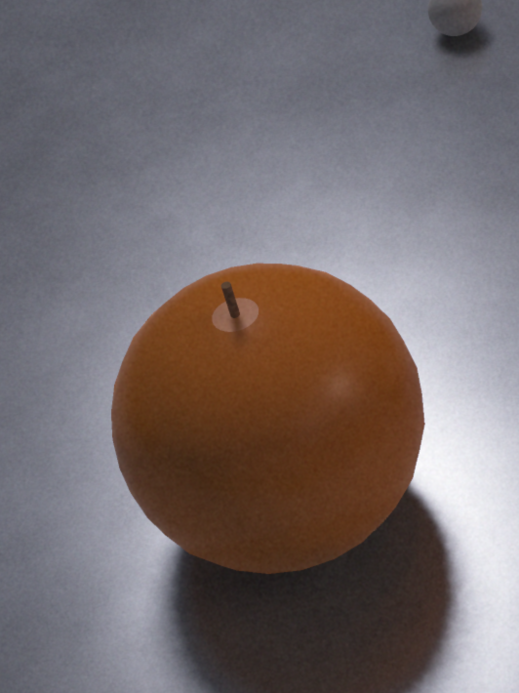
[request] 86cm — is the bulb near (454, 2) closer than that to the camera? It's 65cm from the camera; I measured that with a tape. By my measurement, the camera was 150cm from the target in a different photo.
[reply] yes
